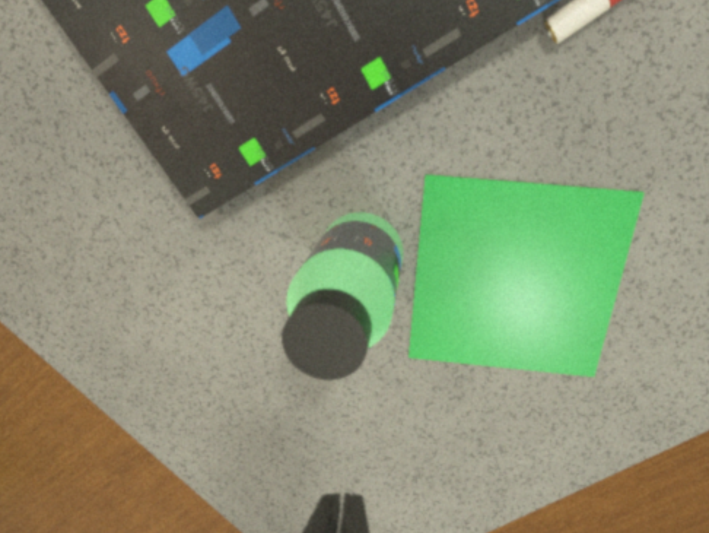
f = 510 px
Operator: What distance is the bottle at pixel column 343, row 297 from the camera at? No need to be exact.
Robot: Around 18 cm.
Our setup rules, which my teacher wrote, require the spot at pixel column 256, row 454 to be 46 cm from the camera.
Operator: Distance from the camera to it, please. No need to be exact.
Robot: Around 32 cm.
